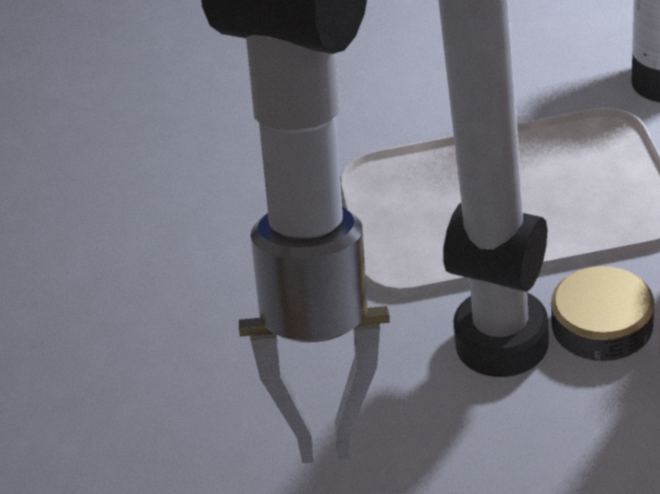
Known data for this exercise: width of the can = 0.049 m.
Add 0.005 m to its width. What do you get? It works out to 0.054 m.
